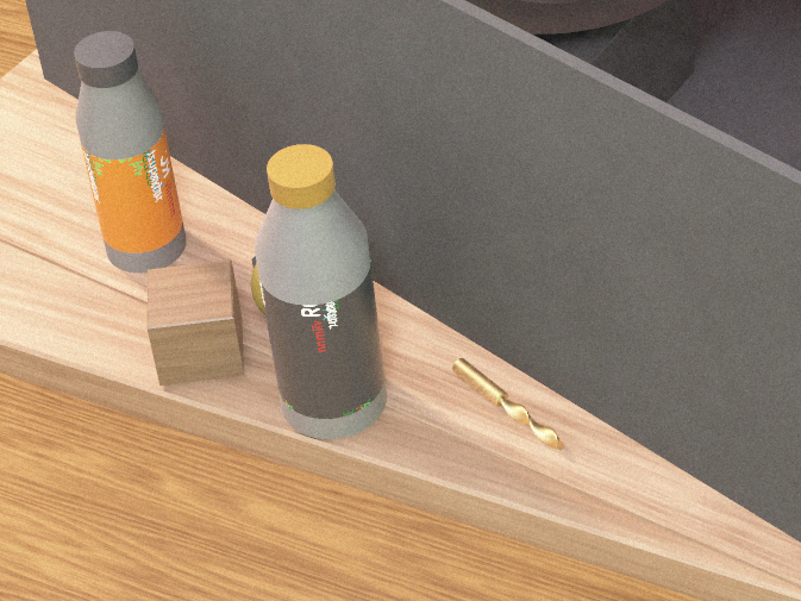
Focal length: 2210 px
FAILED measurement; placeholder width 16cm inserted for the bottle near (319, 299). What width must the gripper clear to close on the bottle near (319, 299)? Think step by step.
Distance from the camera: about 104.2 cm
Edge pixels: (263, 300), (373, 282)
Apparent span = sqrt((373 - 263)^2 + (300 - 282)^2) = 111 px
Physical span = distance from the camera * apparent span / focal length = 104.2 * 111 / 2210 = 5.2 cm
